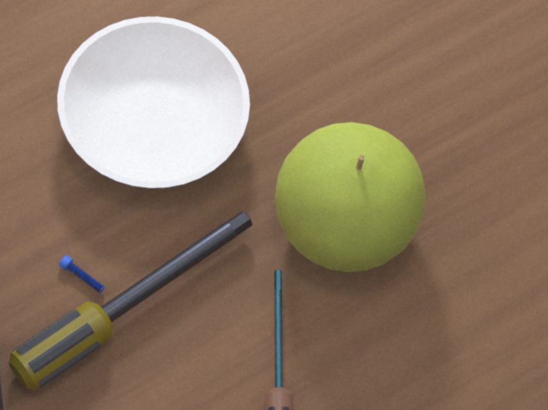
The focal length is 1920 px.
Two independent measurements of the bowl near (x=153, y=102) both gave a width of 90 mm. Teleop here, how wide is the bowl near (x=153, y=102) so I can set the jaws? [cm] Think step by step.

Physical span = 9.0 cm, as given
No estimate is needed, so the answer is 9.0 cm.
